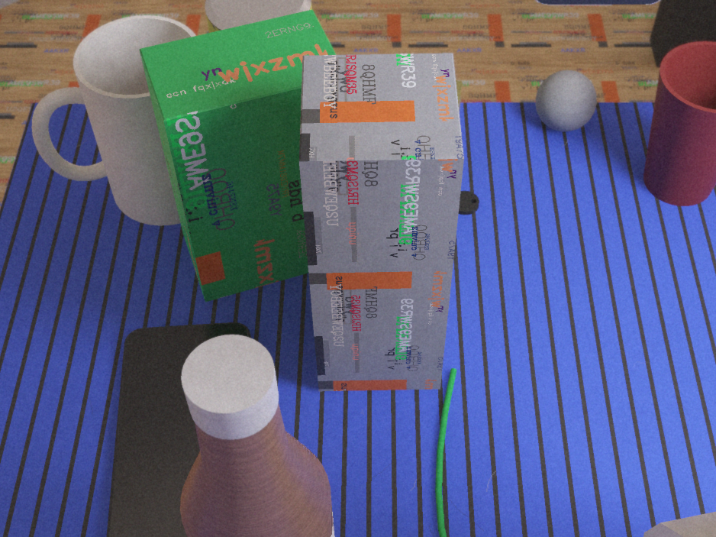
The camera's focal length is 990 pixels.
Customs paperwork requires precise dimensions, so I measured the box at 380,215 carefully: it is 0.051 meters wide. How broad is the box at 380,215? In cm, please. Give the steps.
Real size ≈ 5.1 cm, as given
So the width is 5.1 cm.
